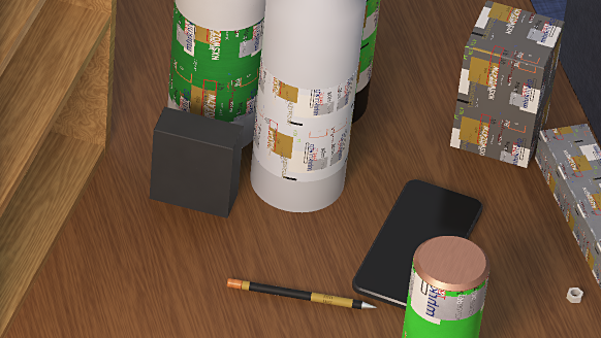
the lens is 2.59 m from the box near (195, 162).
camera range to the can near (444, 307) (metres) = 2.45
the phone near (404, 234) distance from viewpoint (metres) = 2.62
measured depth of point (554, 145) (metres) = 2.67
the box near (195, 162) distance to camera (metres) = 2.59
